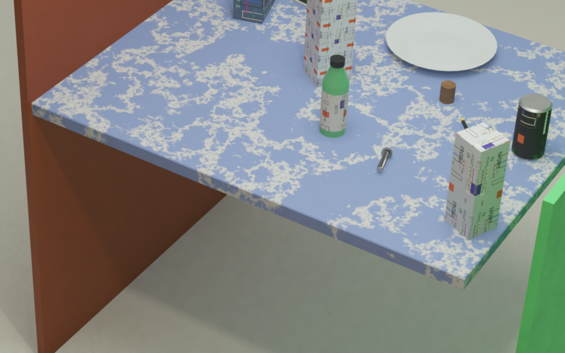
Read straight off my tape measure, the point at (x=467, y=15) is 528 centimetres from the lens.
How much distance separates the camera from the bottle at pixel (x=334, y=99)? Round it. 329 centimetres
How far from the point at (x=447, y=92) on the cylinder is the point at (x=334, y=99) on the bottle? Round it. 30 centimetres
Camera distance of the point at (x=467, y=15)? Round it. 528 centimetres
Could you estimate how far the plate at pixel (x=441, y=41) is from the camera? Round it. 367 centimetres
